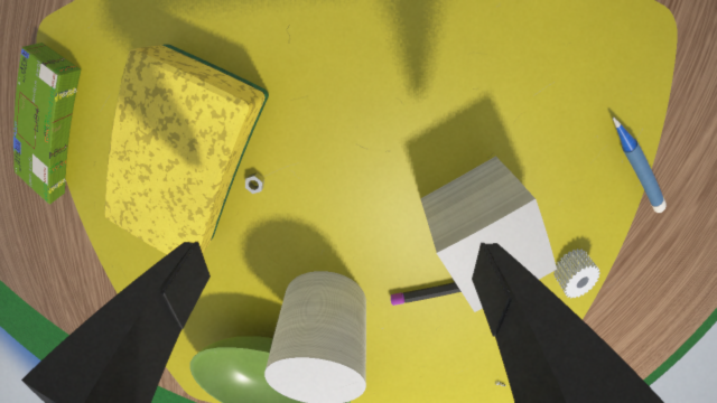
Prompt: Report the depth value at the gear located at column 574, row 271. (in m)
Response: 0.181 m

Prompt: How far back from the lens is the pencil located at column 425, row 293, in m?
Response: 0.203 m

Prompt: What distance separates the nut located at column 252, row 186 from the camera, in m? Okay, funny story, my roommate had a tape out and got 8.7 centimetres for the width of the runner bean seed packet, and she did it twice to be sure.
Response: 0.171 m

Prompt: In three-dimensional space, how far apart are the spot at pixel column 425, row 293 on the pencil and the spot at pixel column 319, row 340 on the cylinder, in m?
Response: 0.082 m

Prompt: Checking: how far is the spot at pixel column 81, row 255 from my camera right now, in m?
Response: 0.211 m

